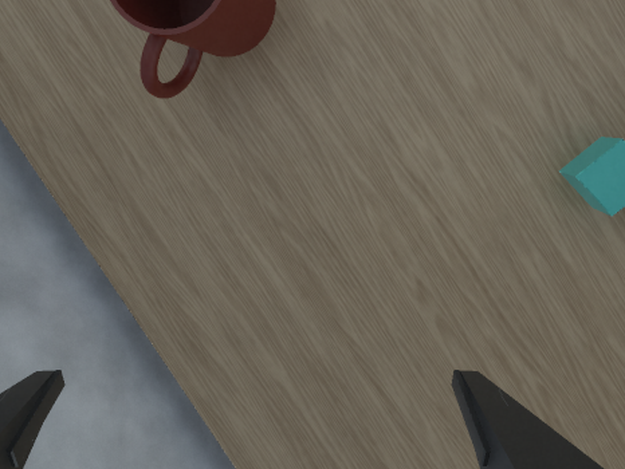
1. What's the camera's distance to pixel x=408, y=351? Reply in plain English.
The z-distance from the camera to pixel x=408, y=351 is 39.2 cm.
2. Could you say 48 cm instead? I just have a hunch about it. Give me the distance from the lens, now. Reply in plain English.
The depth of pixel x=408, y=351 is 39.2 cm.
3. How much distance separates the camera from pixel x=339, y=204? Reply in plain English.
Pixel x=339, y=204 is at a depth of 37.5 cm.
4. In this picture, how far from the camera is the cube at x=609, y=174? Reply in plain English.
The depth of the cube at x=609, y=174 is 31 cm.
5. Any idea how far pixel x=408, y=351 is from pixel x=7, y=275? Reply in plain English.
The 3D distance between pixel x=408, y=351 and pixel x=7, y=275 comes to 30 cm.
